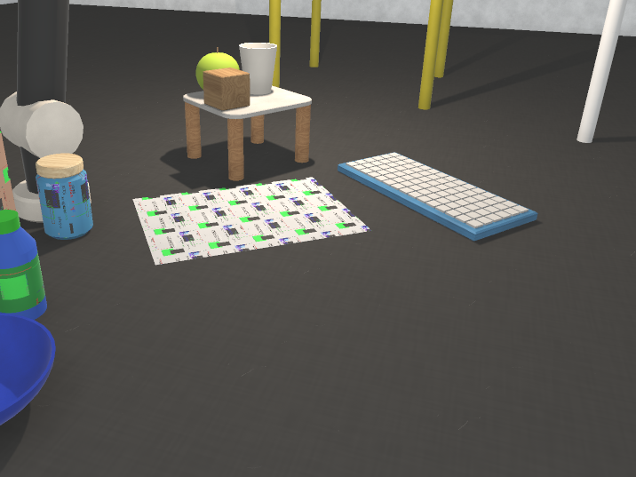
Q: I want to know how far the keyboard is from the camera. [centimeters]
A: approximately 88 centimetres
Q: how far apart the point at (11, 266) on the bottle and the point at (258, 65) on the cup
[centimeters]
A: approximately 58 centimetres
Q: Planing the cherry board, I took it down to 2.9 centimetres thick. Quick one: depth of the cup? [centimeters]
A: approximately 101 centimetres
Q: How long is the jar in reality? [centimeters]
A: approximately 11 centimetres
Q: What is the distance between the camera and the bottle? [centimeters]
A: approximately 58 centimetres
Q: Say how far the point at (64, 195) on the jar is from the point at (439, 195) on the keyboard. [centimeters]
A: approximately 53 centimetres
